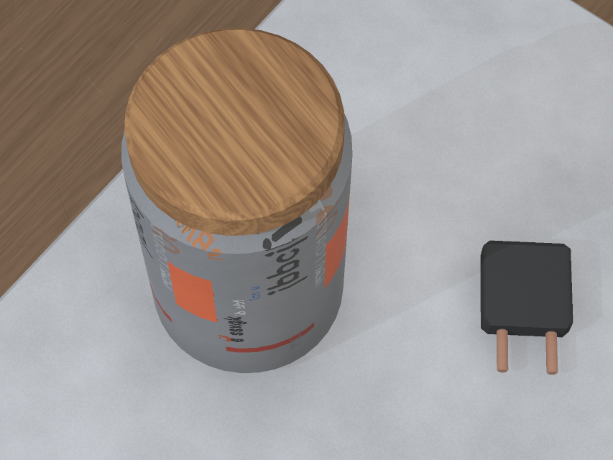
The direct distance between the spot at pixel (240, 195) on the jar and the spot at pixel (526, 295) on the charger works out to 16.3 cm.
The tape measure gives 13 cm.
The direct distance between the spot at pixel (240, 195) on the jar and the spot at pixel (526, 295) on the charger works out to 13 cm.
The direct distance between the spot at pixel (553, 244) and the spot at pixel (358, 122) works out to 7.8 cm.
